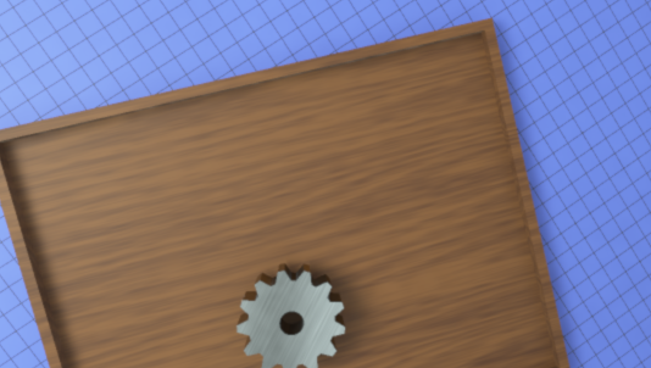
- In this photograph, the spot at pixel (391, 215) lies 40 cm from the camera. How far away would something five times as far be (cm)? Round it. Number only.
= 200
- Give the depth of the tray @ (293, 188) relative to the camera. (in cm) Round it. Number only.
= 40
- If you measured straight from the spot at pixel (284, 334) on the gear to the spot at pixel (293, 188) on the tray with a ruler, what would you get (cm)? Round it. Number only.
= 10
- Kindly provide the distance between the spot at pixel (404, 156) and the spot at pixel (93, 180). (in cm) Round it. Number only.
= 21
